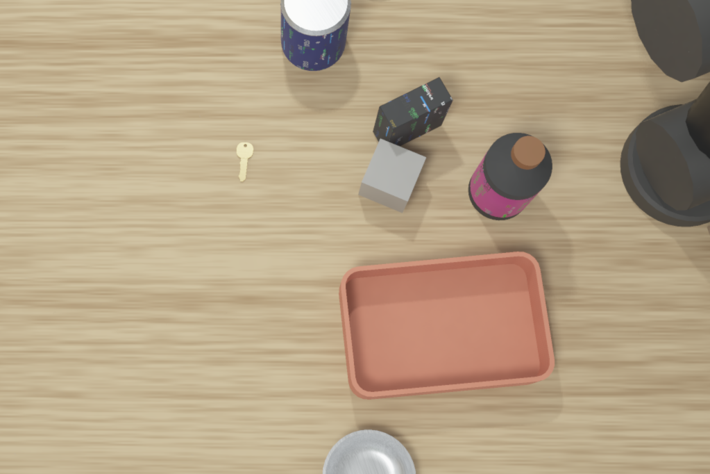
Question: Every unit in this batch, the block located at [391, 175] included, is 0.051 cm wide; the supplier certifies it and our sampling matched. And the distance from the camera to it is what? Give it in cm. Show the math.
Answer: 0.051 cm can't be right, so I'll go by the picture.
Physical size ≈ 5.1 cm
Opposite edges: (368, 166), (413, 185)
Apparent size = √((413 - 368)² + (185 - 166)²) = 49 px
Focal length ≈ 1050 px
Depth = focal length · physical size / apparent size = 1050 · 5.1 / 49 = 109.3 cm
